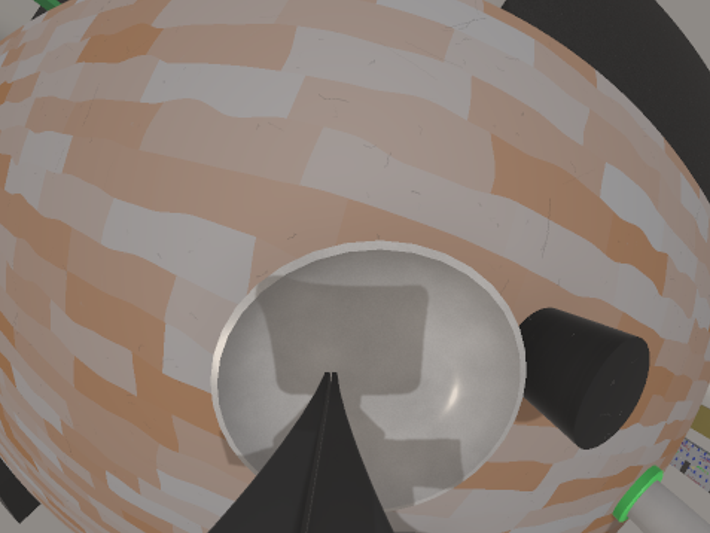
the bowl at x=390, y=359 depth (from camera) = 12.4 centimeters
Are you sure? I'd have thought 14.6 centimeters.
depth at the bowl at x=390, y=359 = 12.4 centimeters
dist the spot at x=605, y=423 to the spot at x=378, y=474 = 11.1 centimeters
